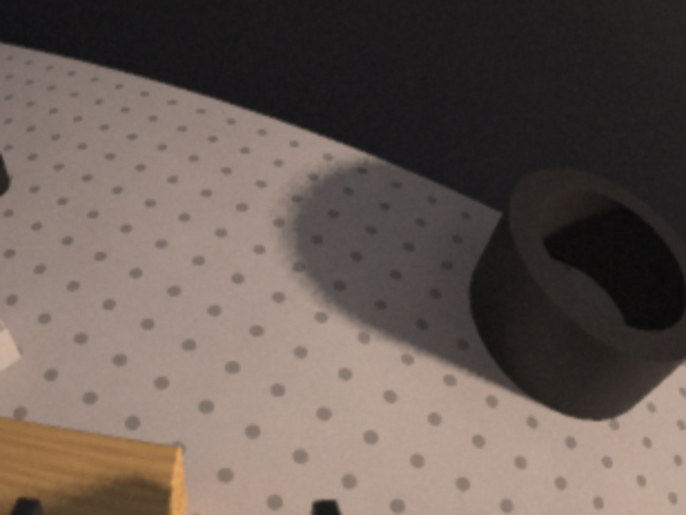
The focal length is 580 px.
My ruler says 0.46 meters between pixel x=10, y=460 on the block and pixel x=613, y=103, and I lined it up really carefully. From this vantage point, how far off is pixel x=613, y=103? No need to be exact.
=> The depth is 0.42 meters.
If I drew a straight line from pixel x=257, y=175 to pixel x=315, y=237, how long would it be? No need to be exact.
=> Straight line: 0.04 meters.
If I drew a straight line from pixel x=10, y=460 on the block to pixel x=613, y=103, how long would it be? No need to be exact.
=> I get 0.46 meters.
